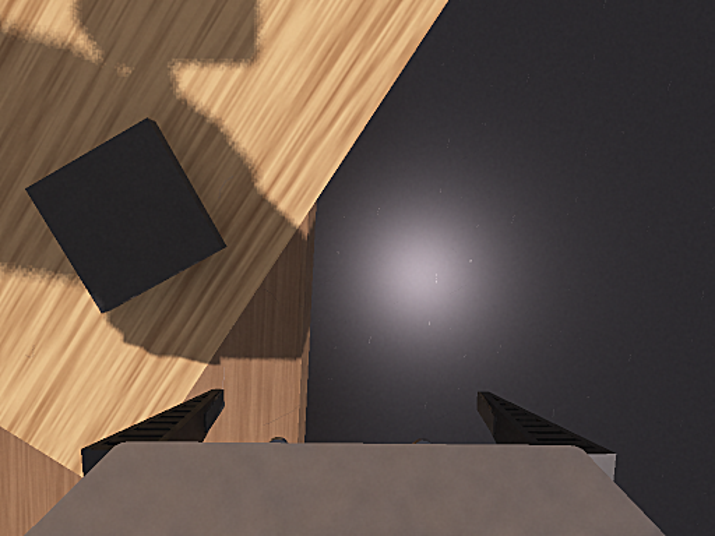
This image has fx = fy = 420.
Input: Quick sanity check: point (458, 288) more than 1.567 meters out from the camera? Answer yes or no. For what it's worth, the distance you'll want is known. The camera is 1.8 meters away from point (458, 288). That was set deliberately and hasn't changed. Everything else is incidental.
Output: yes
